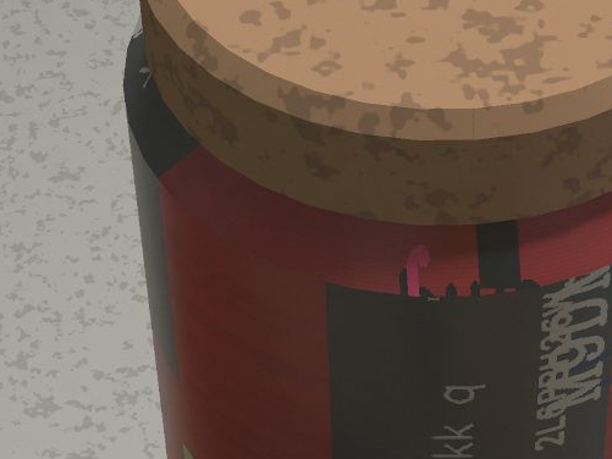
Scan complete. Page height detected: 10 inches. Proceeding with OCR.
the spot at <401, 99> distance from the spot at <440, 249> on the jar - 0.7 inches
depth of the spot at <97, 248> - 57.3 inches
